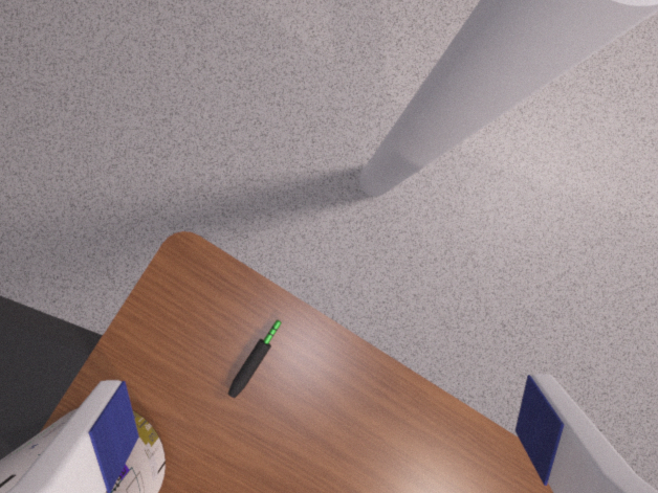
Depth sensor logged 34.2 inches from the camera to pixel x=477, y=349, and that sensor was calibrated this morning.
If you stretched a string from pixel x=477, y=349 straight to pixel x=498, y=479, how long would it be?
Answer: 29.3 inches
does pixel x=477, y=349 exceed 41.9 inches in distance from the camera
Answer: no
